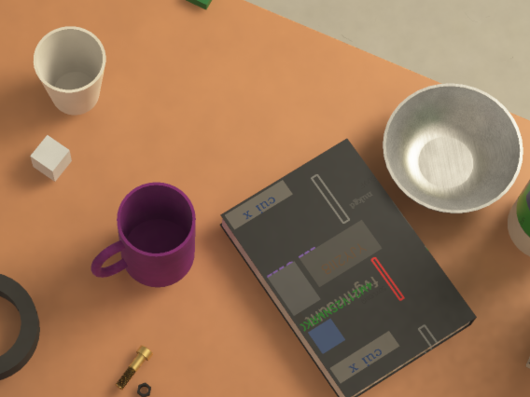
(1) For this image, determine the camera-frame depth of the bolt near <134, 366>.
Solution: It's 1.38 m away.
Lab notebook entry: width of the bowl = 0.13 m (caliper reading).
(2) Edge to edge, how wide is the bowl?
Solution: 0.13 m wide.
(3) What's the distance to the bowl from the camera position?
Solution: 1.33 m from the camera.
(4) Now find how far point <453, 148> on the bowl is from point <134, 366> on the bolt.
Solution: 0.37 m
